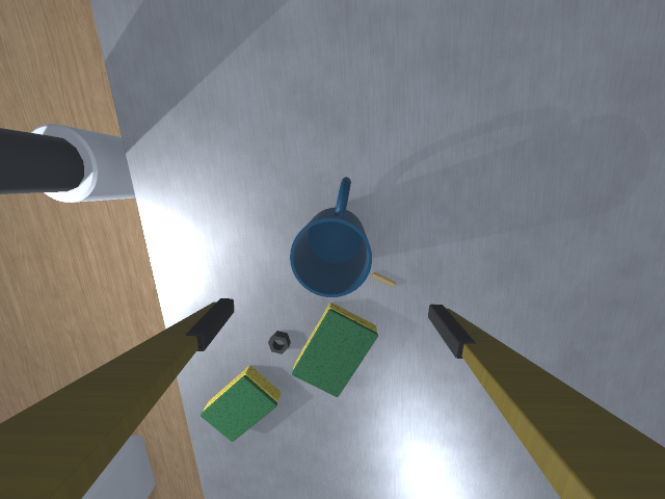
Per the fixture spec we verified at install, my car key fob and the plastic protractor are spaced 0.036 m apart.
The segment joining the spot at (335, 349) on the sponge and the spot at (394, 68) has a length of 0.34 m.
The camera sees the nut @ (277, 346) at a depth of 0.38 m.
